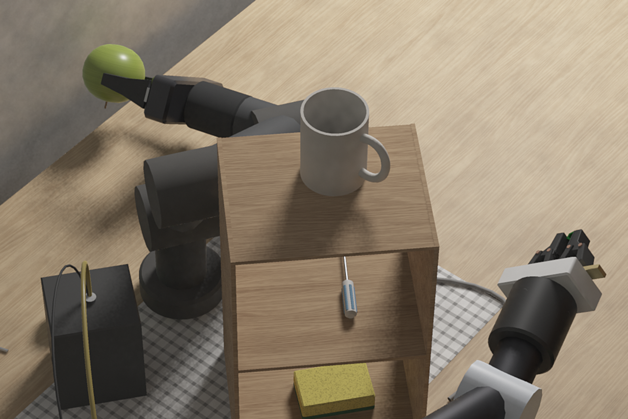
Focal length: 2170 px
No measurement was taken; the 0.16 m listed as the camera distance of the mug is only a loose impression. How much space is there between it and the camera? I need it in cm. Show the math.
True size ≈ 8.3 cm
Edge pixels: (300, 154), (368, 129)
Size in the image = √((368 - 300)² + (154 - 129)²) = 72 px
Distance = focal length · true size / size in the image = 2170 · 8.3 / 72 = 250.2 cm
